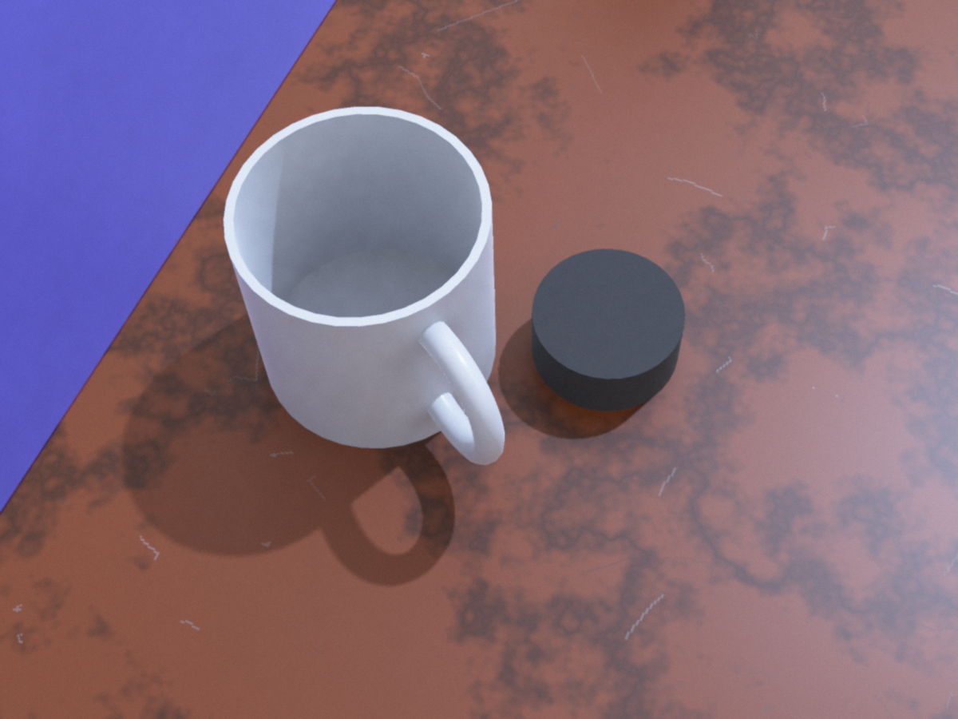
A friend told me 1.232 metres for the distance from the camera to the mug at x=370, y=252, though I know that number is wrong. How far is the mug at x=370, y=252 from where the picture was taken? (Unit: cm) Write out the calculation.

Actual size ≈ 11.7 cm
Edges: (351, 108), (370, 448)
Size in pixels = √((370 − 351)² + (448 − 108)²) = 341 px
Focal length ≈ 1430 px
Distance = focal length × actual size / size in pixels = 1430 × 11.7 / 341 = 49.1 cm
